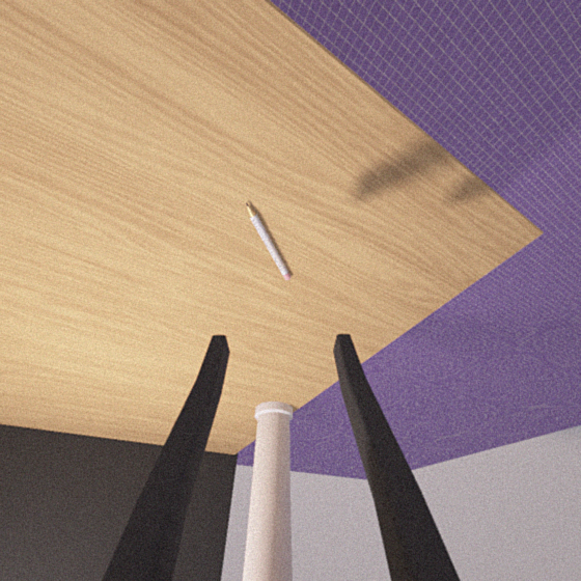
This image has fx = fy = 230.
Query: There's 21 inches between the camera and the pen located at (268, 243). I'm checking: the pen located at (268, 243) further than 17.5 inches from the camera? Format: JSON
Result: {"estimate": true}
